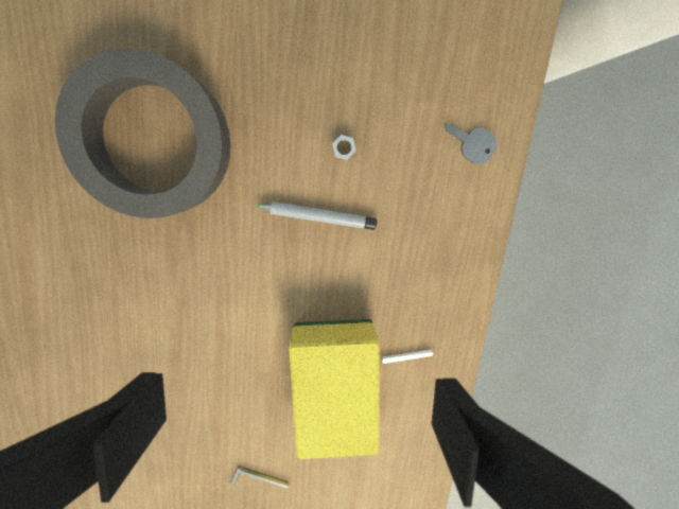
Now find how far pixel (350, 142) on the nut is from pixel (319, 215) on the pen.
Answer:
5.9 cm.
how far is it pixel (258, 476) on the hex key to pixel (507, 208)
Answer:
33.6 cm.
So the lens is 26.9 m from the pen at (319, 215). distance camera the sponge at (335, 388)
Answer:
27.3 cm.
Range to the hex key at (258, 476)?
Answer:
33.4 cm.
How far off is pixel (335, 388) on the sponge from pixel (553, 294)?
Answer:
64.8 cm.
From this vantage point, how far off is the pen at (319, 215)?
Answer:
I think there's been a mix-up: it looks like 26.9 cm, not 26.9 m.
